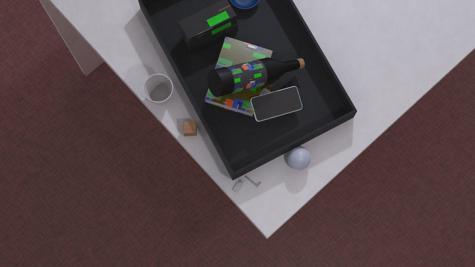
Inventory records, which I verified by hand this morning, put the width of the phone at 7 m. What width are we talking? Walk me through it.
7 m can't be right, so I'll go by the picture.
Distance from the camera: about 228.4 cm
Opposite edges: (272, 92), (279, 115)
Span in pixels = sqrt((279 - 272)^2 + (115 - 92)^2) = 24 px
Focal length: about 800 px
Real span = distance from the camera * span in pixels / focal length = 228.4 * 24 / 800 = 6.9 cm
